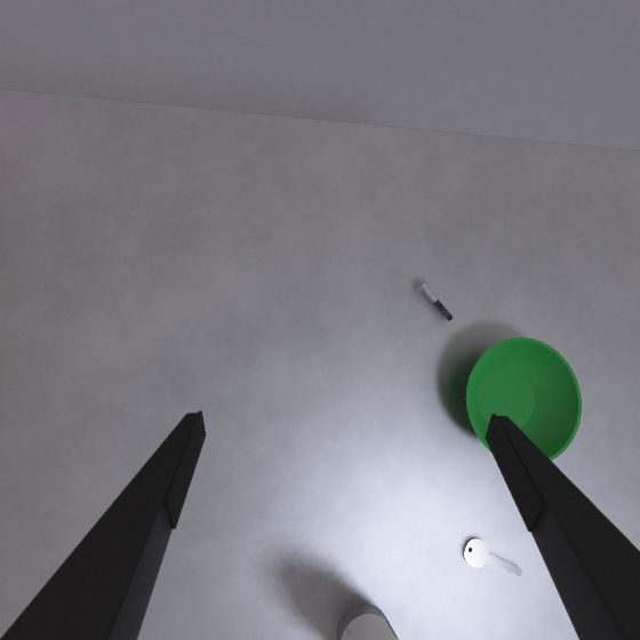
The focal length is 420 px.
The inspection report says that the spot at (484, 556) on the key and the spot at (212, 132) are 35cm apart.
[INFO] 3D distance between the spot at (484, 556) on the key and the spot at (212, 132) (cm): 35
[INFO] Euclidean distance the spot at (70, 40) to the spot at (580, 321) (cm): 103
